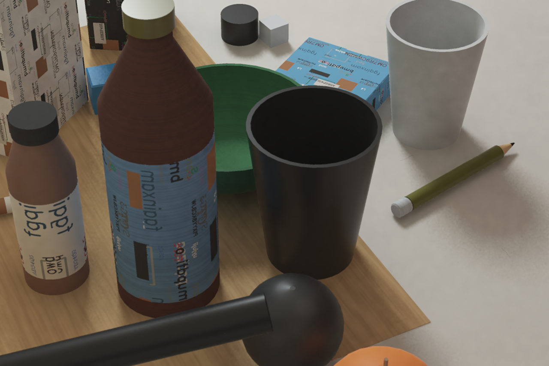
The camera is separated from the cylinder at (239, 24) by 102.6 centimeters.
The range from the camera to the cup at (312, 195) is 75.4 centimeters.
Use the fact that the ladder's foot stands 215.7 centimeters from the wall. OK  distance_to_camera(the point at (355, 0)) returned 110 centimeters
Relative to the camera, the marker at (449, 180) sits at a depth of 88.5 centimeters.
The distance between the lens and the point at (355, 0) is 110 centimeters.
